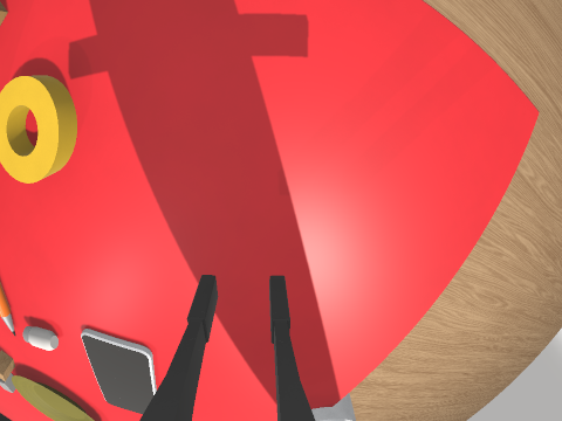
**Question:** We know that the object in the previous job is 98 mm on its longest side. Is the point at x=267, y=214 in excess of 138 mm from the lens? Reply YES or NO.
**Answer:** YES.

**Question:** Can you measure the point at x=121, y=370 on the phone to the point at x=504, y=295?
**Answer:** About 2322 mm.

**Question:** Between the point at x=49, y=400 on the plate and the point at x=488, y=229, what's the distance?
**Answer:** About 1902 mm.

